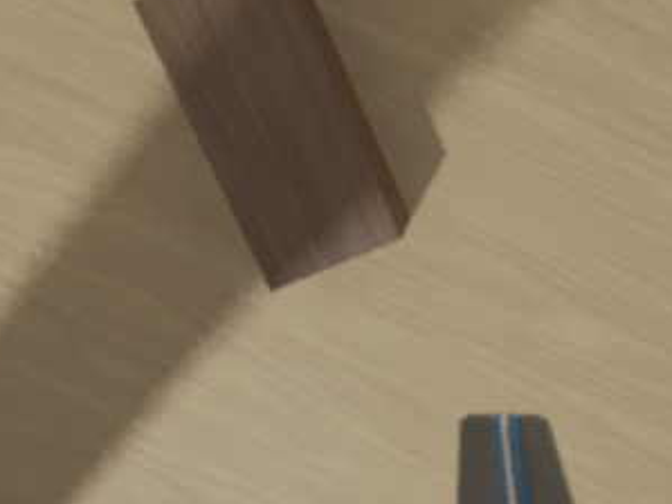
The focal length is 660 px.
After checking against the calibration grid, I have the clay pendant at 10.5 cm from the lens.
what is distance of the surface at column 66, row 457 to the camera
Seen from the camera, the surface at column 66, row 457 lies at a depth of 29.5 cm.
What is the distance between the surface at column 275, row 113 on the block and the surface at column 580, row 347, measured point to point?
As the crow flies, the surface at column 275, row 113 on the block to the surface at column 580, row 347 is 13.9 cm.
